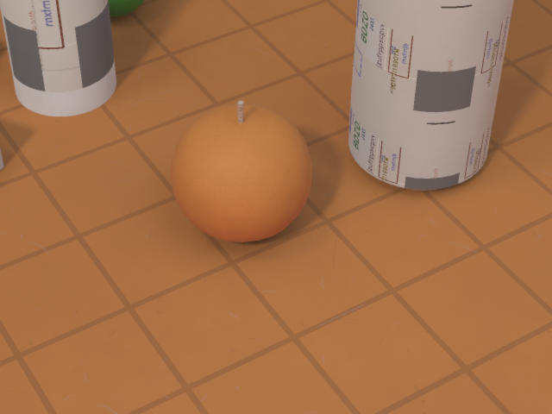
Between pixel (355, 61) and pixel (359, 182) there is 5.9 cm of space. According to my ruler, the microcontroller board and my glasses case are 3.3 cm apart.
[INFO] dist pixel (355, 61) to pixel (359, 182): 5.9 cm
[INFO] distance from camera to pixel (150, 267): 50.4 cm
